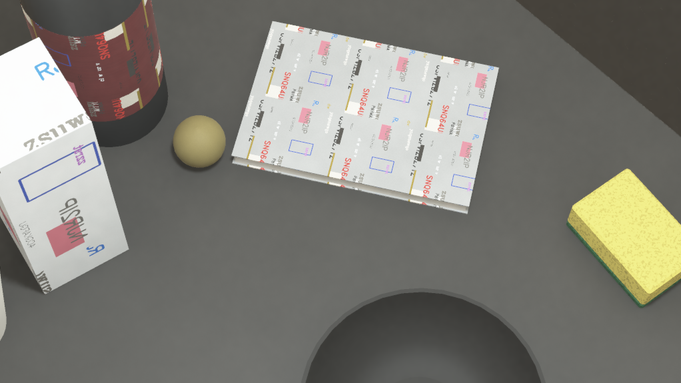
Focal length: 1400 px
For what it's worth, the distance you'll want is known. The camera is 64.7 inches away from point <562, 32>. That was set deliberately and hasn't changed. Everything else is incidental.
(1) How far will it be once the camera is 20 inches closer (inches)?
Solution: 44.7 inches.
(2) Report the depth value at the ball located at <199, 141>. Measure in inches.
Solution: About 40.9 inches.
